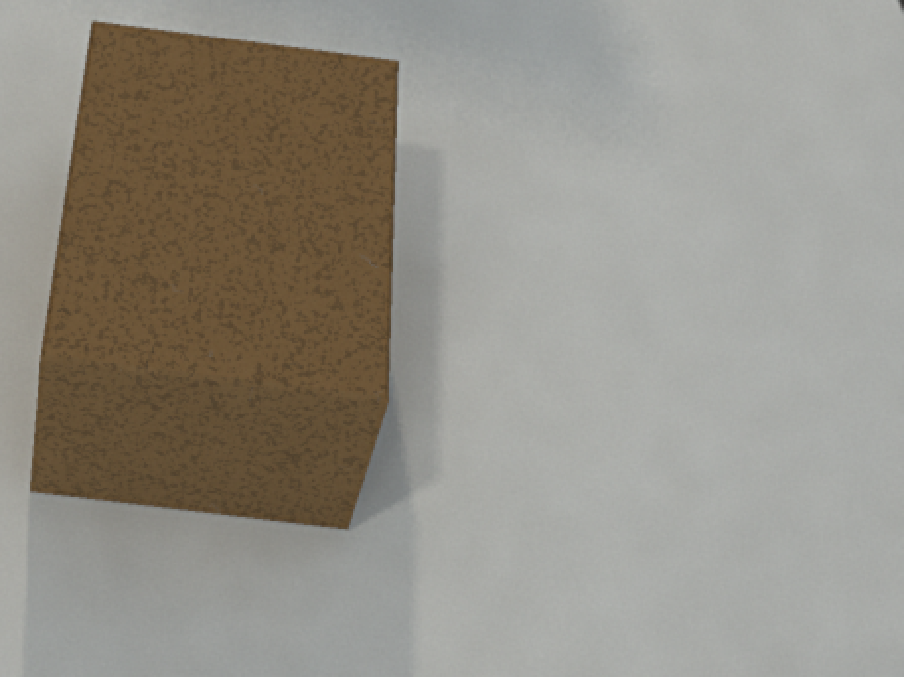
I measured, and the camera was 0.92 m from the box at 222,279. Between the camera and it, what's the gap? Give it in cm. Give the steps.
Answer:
Depth = 92.0 cm (your figure)
There's nothing to calculate: the depth is 92.0 cm.
